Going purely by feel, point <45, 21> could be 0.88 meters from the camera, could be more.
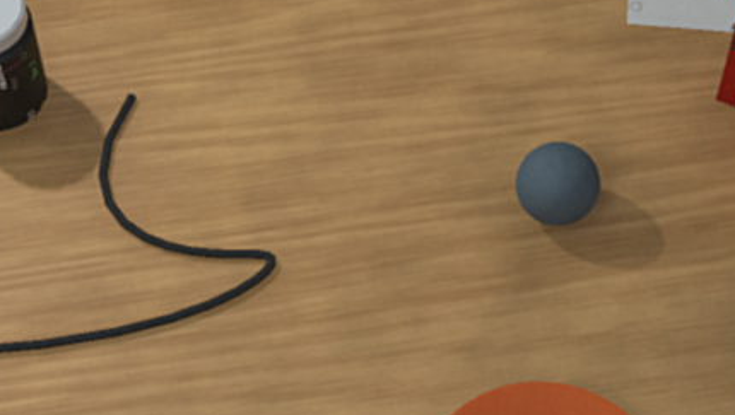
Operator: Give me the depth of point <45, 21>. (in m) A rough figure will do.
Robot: 1.29 meters
